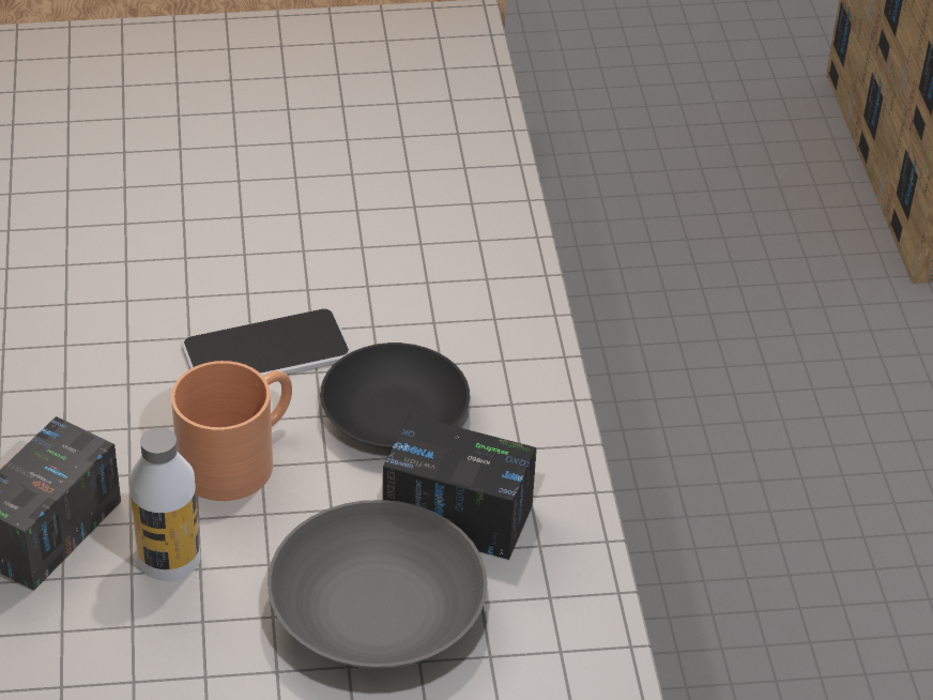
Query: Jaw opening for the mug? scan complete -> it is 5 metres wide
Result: I think there's been a mix-up: it looks like 0.09 metres, not 5 metres.
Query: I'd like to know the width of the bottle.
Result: About 0.05 metres.
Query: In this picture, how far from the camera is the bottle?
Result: About 1.83 metres.
